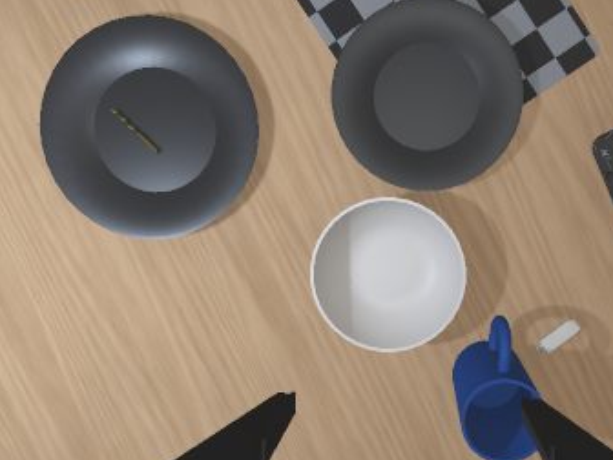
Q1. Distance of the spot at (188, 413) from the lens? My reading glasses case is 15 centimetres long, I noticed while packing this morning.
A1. about 52 centimetres

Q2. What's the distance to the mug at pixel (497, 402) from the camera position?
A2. about 44 centimetres

